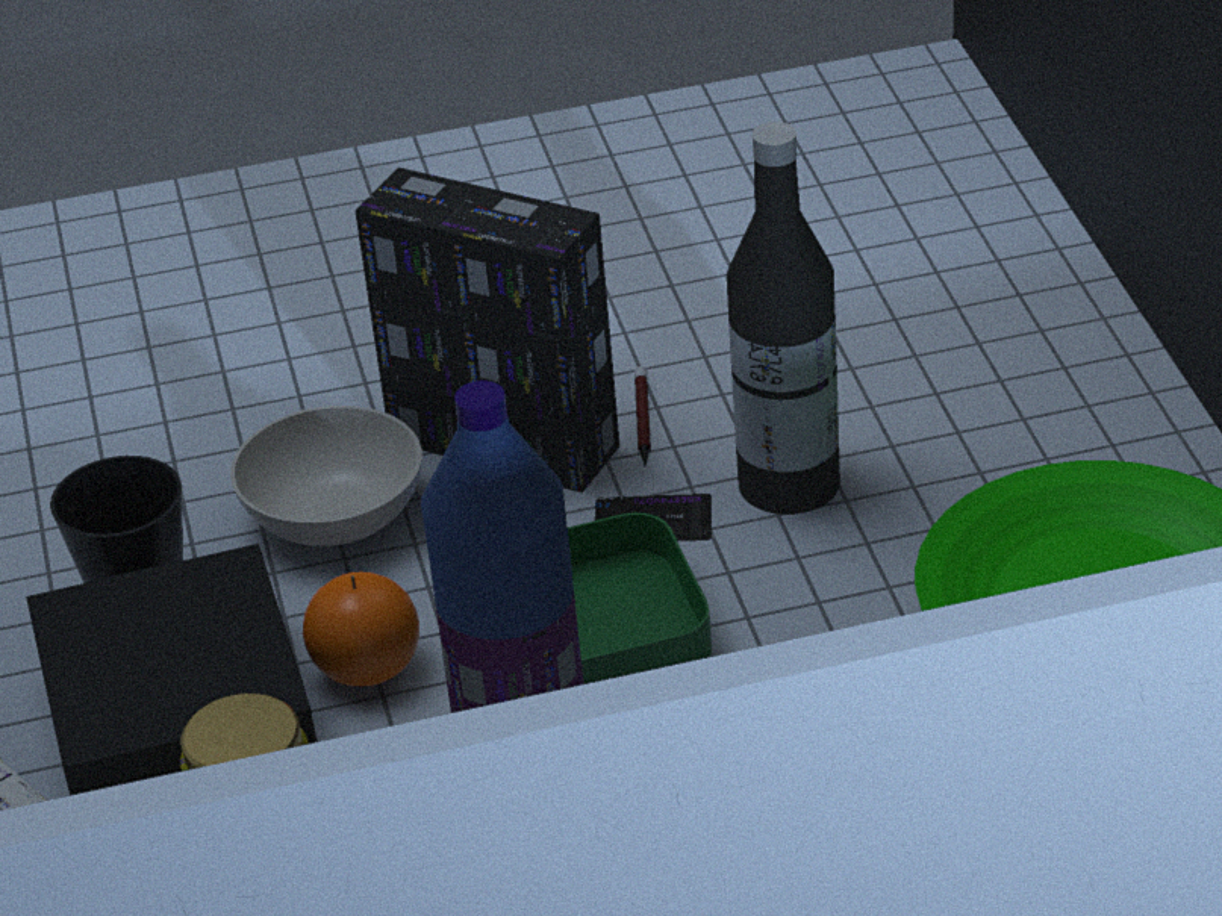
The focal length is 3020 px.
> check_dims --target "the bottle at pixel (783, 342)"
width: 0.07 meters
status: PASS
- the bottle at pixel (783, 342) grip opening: 0.07 meters
